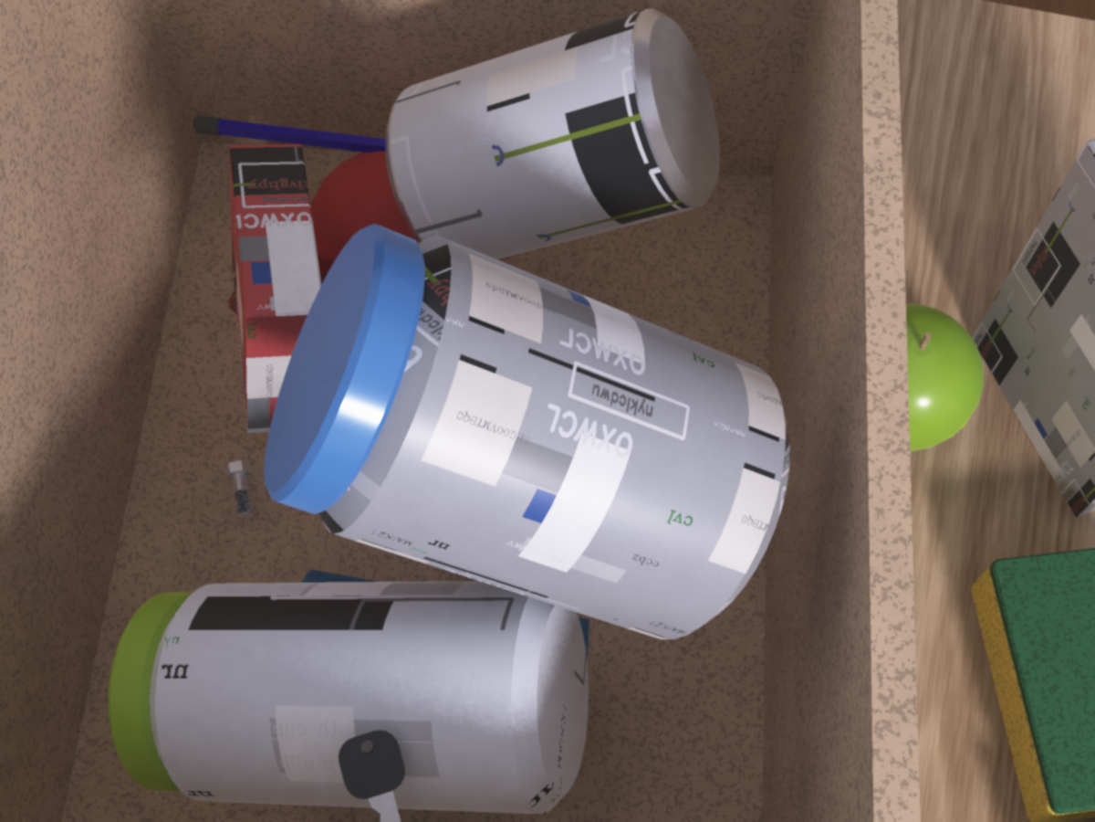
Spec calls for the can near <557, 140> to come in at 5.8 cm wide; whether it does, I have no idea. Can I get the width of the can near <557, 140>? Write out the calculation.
Distance ≈ 53.6 cm
Edges: (521, 49), (582, 237)
Apparent size = √((582 - 521)² + (237 - 49)²) = 198 px
Focal length ≈ 1440 px
True size = distance × apparent size / focal length = 53.6 × 198 / 1440 = 7.4 cm
